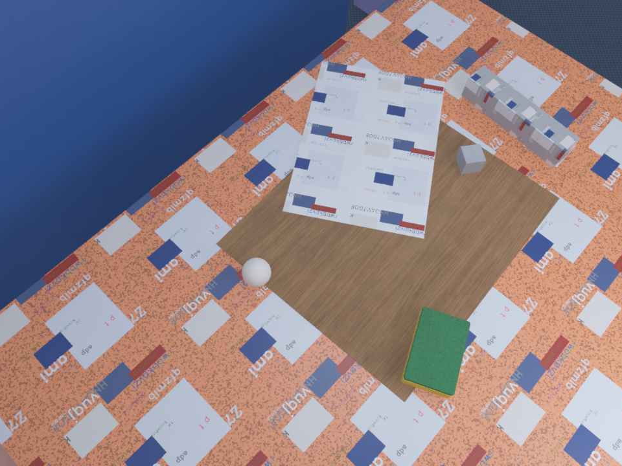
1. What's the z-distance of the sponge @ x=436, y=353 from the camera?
Around 70 cm
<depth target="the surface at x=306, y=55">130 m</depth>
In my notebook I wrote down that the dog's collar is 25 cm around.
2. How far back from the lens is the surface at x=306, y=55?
It looks closer to 130 cm, so I'd double-check that 130 m.
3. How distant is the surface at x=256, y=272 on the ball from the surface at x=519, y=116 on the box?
Around 47 cm
